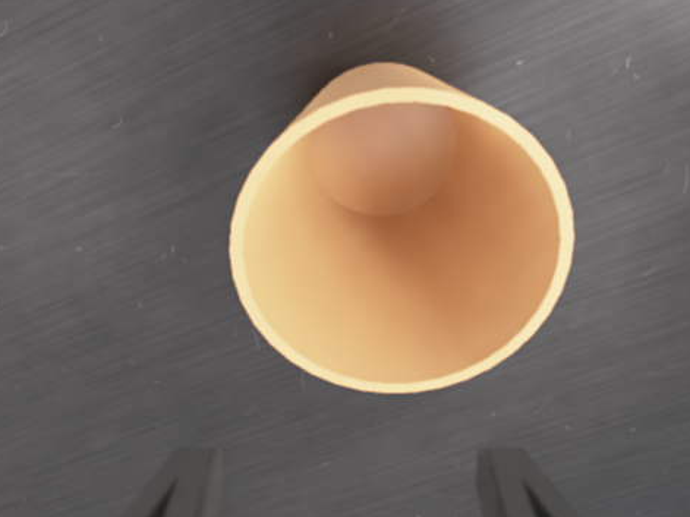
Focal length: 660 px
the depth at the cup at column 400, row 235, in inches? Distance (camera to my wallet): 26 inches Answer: 9.3 inches
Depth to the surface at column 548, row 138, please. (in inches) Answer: 9.4 inches
